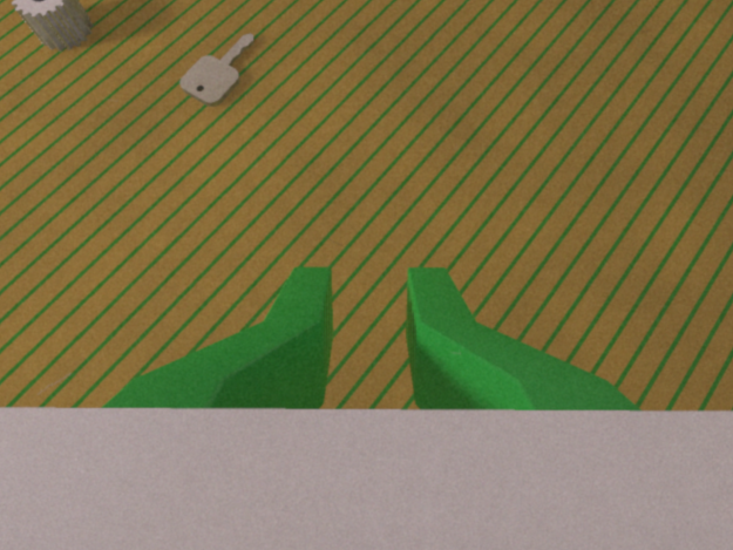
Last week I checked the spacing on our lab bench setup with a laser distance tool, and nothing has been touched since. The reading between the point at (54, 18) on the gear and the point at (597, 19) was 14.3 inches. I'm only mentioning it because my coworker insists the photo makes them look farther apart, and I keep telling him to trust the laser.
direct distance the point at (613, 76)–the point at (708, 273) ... 5.6 inches
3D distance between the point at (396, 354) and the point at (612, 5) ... 11.6 inches
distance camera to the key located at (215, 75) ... 12.4 inches
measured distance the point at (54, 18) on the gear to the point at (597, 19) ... 14.3 inches
